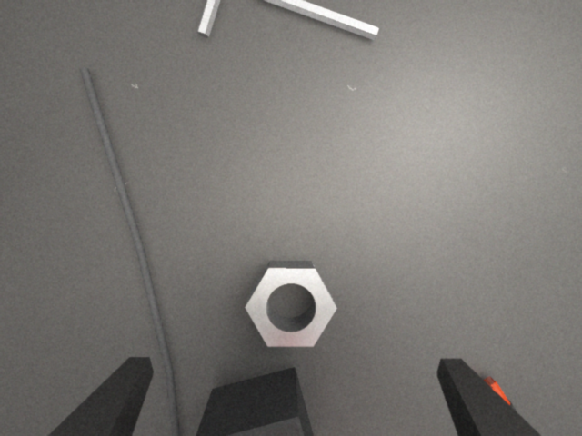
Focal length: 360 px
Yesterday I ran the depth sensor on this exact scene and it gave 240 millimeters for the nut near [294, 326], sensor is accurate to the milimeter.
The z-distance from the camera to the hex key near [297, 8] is 236 millimeters.
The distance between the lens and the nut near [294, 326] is 240 millimeters.
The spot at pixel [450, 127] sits 250 millimeters from the camera.
